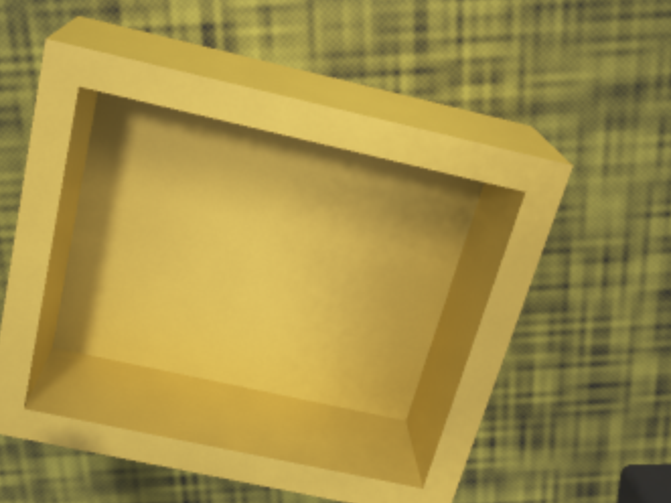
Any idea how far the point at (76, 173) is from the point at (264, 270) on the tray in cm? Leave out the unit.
4.4

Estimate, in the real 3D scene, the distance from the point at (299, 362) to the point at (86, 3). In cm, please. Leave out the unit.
8.6

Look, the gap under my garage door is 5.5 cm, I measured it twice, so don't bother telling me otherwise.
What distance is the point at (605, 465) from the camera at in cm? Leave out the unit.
22.9

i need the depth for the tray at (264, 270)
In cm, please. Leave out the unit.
20.3

